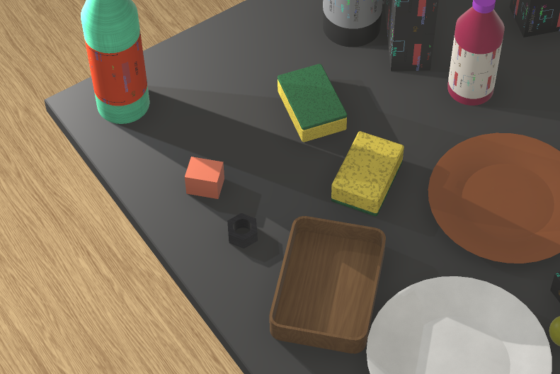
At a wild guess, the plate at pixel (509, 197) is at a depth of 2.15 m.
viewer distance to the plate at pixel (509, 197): 1.84 m
